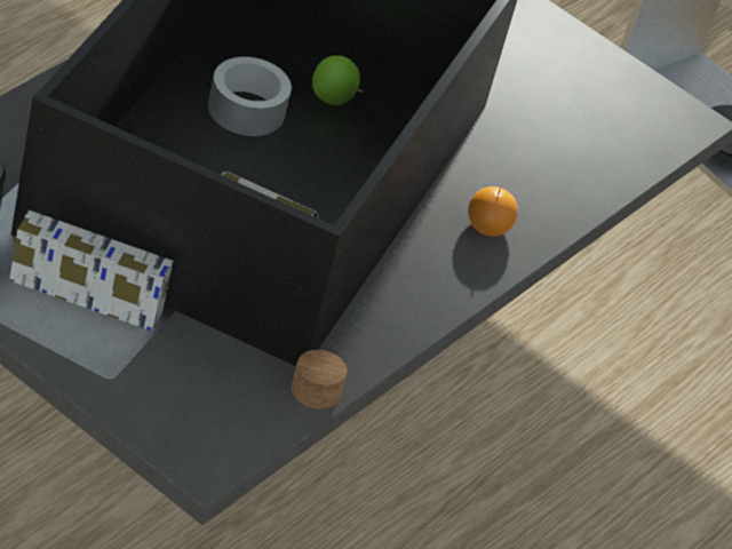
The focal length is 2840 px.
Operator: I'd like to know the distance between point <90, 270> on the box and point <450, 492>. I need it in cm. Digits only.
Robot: 104
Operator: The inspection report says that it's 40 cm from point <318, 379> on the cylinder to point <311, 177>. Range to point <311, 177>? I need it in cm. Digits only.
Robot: 362
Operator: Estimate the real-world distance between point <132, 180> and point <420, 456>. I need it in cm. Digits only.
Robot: 108
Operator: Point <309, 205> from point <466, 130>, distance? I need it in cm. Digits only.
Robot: 27
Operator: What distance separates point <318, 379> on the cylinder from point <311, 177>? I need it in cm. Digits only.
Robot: 40
